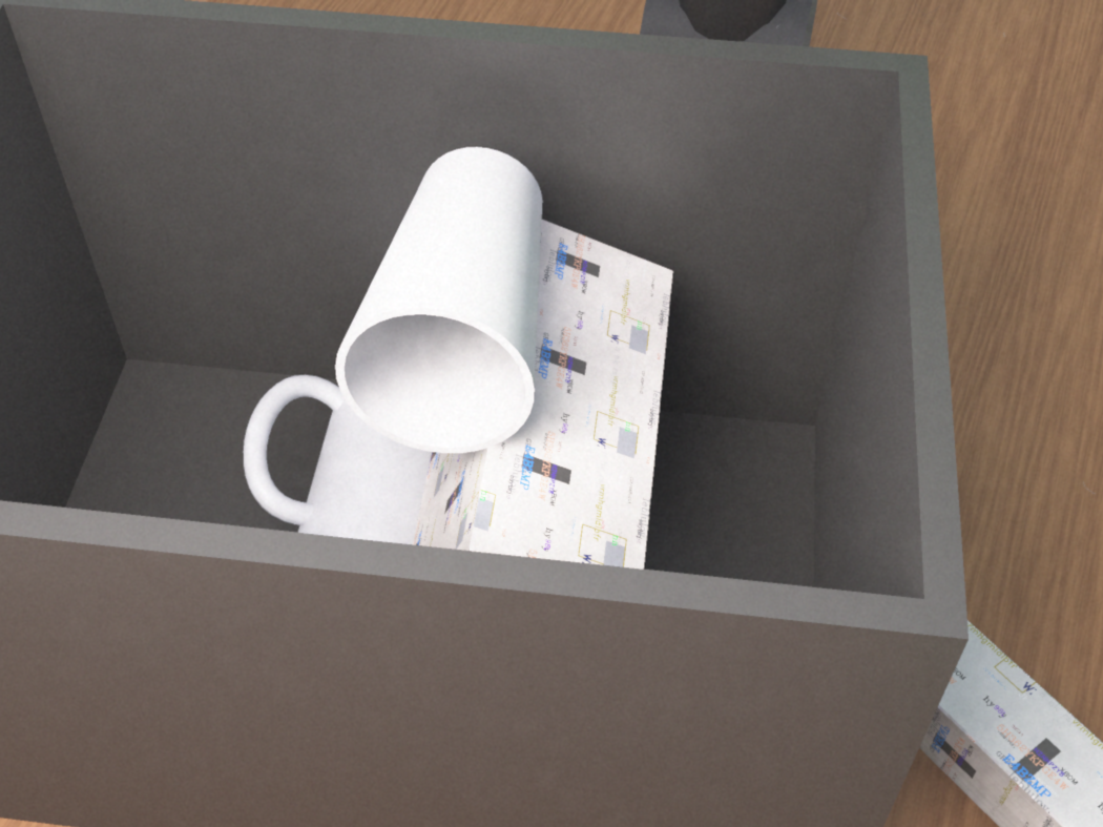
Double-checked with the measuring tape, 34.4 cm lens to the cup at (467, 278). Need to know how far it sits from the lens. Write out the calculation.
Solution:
Depth = 34.4 cm, as given
Answer: 34.4 cm
